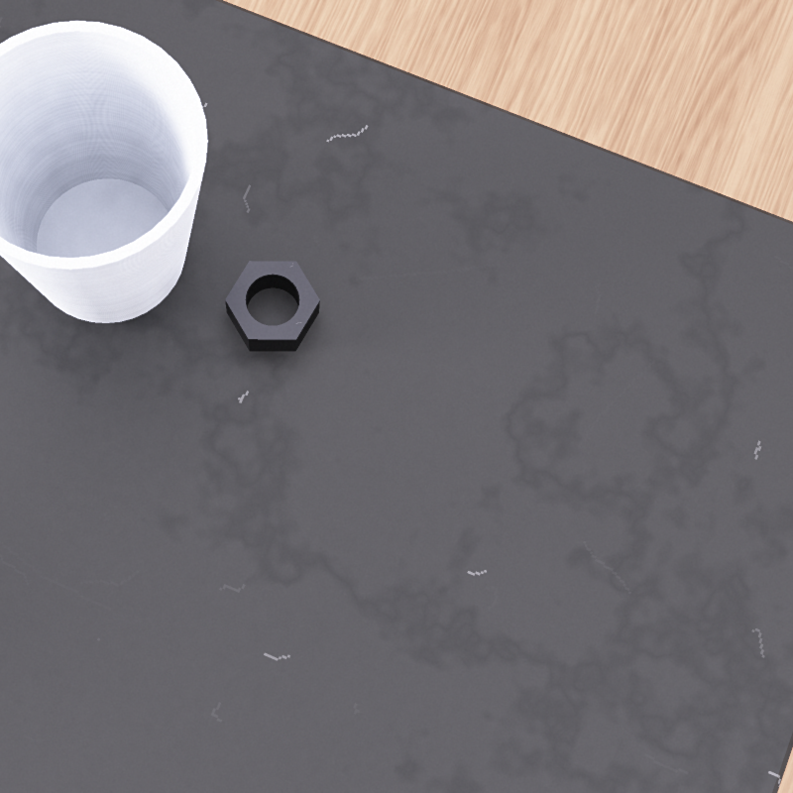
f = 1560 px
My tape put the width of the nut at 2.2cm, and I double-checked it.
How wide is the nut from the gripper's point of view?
2.2cm.
